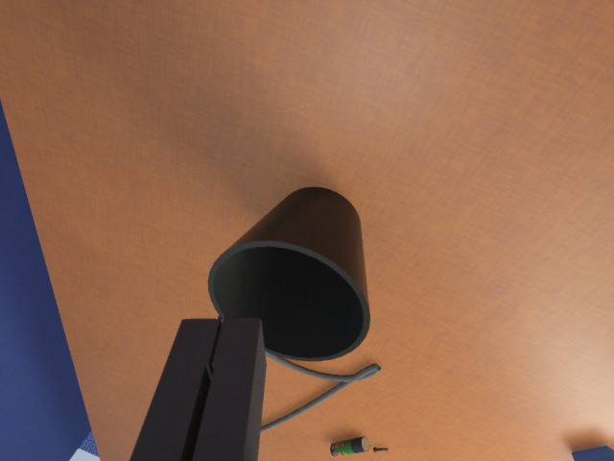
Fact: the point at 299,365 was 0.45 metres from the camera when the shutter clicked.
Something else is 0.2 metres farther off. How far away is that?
Going by the figure you gave, it's 0.65 metres.
